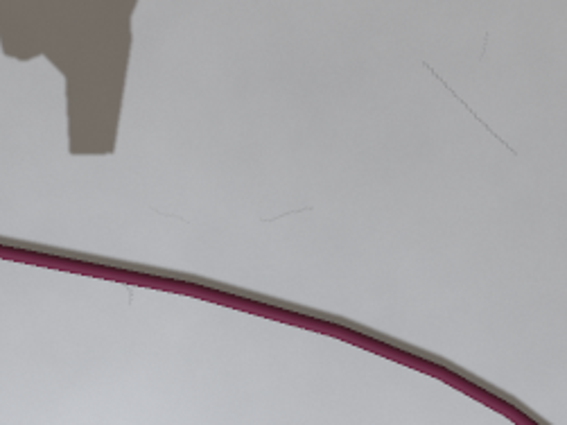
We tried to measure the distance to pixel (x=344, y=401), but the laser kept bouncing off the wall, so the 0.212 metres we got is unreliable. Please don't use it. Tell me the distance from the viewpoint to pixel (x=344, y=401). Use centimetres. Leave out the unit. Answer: 24.9
